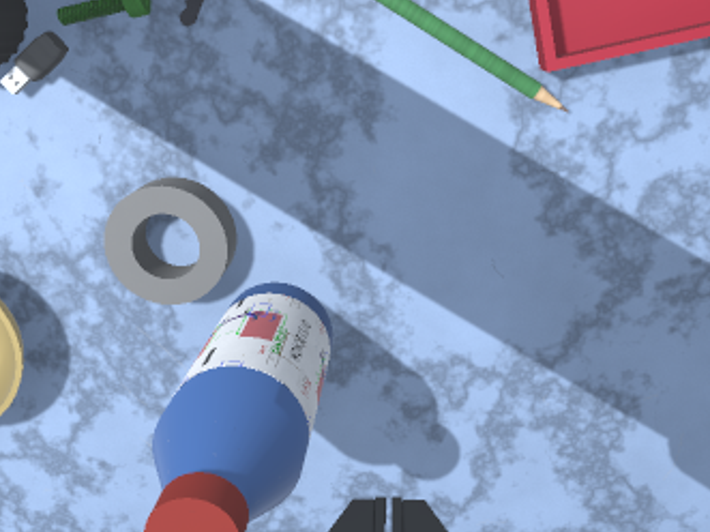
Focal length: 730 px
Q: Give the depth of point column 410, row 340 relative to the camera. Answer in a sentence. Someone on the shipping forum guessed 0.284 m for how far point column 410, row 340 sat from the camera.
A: The z-distance from the camera to point column 410, row 340 is 0.371 m.
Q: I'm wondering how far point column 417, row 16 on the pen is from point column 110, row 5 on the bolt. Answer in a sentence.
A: The direct distance between point column 110, row 5 on the bolt and point column 417, row 16 on the pen works out to 0.134 m.
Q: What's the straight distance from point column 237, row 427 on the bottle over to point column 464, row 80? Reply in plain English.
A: Straight-line distance, point column 237, row 427 on the bottle to point column 464, row 80: 0.18 m.
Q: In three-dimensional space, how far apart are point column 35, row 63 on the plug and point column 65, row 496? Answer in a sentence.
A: As the crow flies, point column 35, row 63 on the plug to point column 65, row 496 is 0.235 m.
